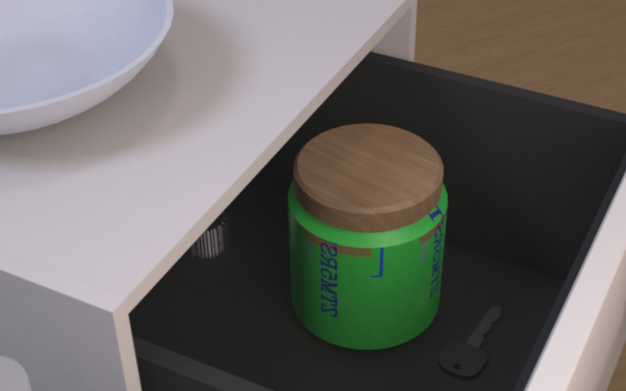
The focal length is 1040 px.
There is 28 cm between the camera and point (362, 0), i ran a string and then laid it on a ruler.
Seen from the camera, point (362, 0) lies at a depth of 28 cm.
